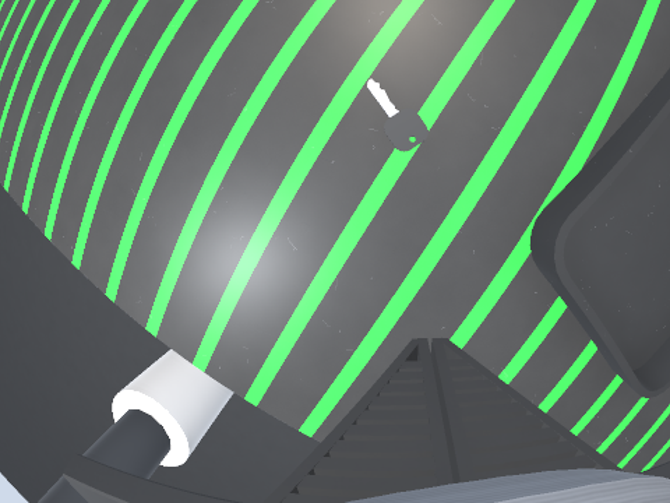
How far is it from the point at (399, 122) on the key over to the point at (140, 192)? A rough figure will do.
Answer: 20 cm
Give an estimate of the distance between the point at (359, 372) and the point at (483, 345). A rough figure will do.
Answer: 9 cm
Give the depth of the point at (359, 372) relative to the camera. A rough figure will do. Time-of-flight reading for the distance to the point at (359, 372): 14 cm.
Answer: 14 cm
